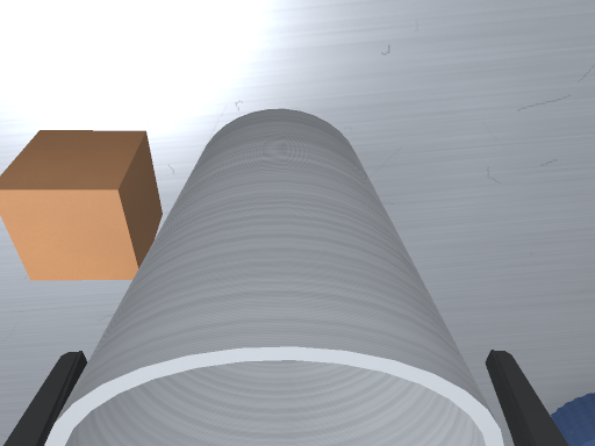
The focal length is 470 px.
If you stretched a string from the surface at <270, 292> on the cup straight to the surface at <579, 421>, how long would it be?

0.259 metres

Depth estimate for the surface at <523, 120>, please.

0.155 metres

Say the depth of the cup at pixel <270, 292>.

0.073 metres

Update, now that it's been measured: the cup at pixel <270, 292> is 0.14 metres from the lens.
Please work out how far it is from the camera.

0.14 metres

